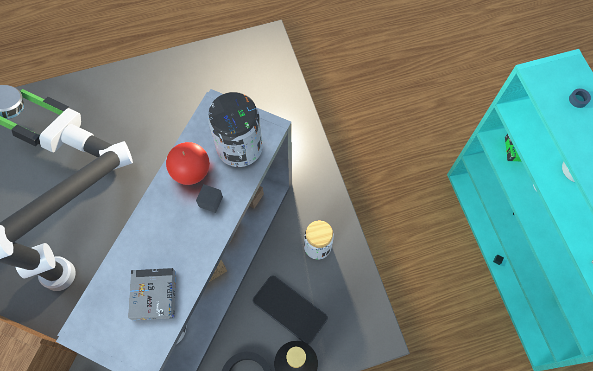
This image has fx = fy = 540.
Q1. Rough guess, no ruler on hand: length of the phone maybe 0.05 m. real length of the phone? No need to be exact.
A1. Around 0.15 m long.

